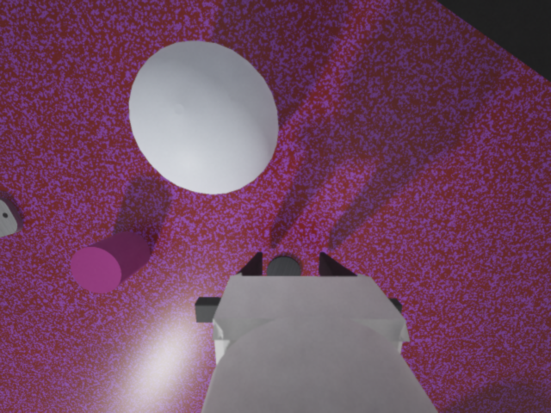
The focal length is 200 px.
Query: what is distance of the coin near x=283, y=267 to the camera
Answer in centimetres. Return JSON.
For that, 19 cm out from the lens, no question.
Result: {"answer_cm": 19}
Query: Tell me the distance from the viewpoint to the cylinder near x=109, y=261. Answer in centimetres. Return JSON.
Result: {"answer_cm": 16}
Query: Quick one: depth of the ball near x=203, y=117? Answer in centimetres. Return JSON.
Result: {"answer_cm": 9}
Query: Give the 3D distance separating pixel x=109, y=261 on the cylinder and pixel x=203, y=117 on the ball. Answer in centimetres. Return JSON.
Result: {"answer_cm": 14}
